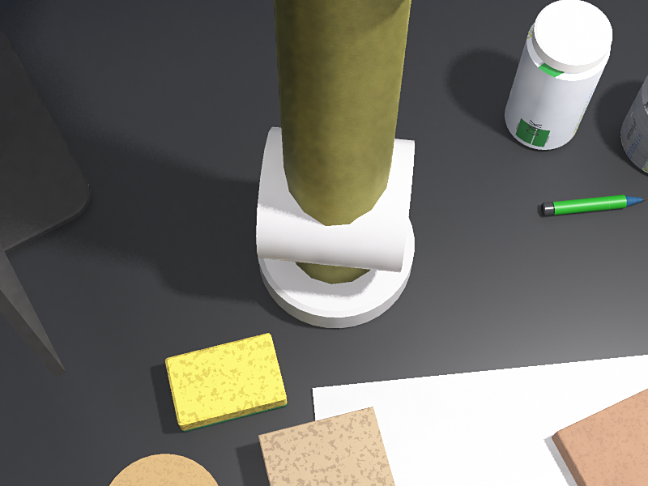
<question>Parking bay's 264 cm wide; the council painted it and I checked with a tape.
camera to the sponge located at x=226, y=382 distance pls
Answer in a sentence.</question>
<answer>The camera is 83.8 cm from the sponge located at x=226, y=382.</answer>
